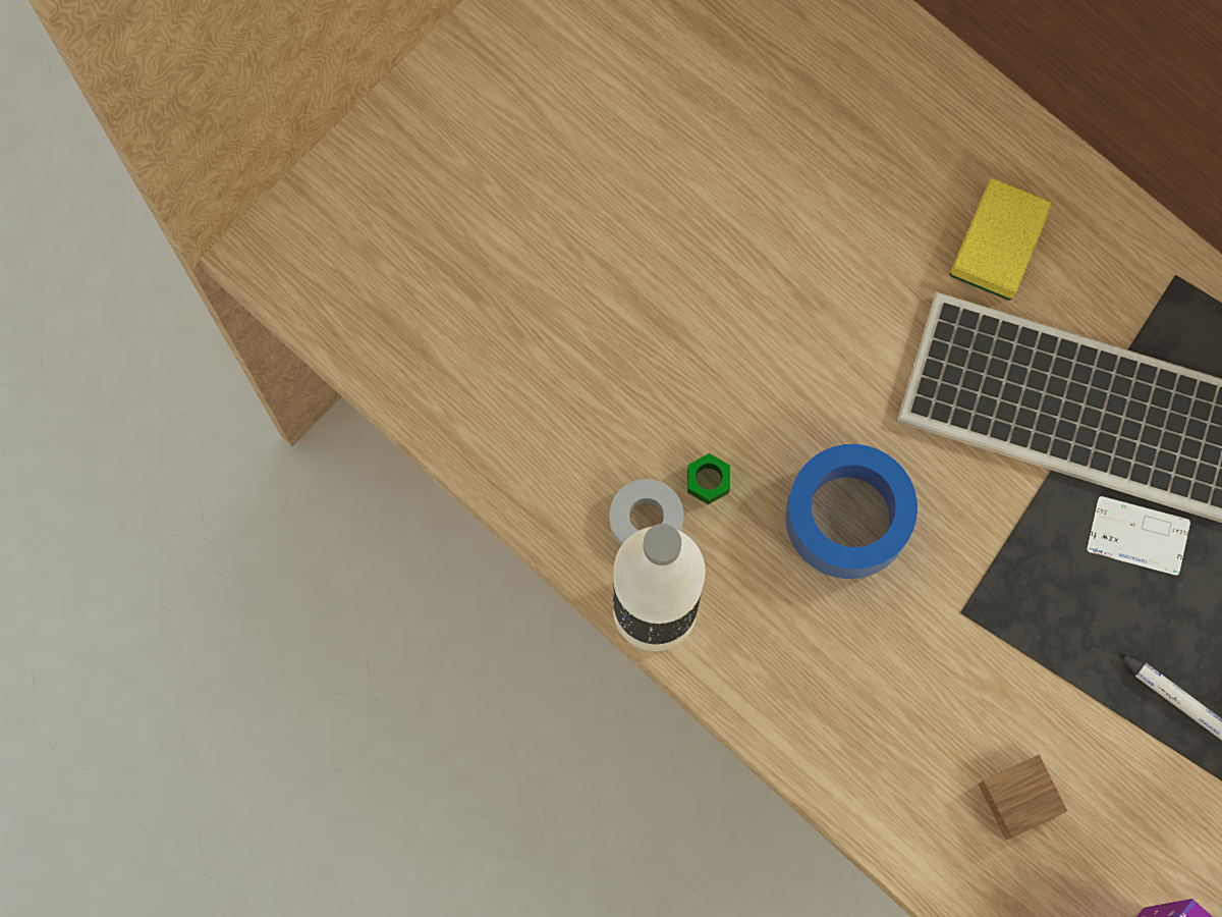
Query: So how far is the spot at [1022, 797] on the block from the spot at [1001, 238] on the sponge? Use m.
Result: I'd say 0.5 meters.
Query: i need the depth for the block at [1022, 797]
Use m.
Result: Roughly 1.9 meters.
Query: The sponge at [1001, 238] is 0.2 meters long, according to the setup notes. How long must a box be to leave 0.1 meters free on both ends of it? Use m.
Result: That comes to 0.4 meters.
